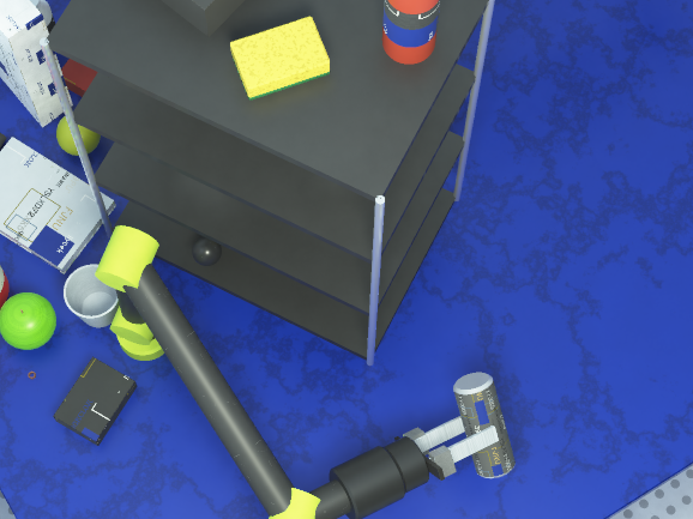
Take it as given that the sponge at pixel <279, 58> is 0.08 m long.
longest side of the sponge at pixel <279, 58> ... 0.08 m.
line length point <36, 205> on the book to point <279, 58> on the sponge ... 0.6 m.
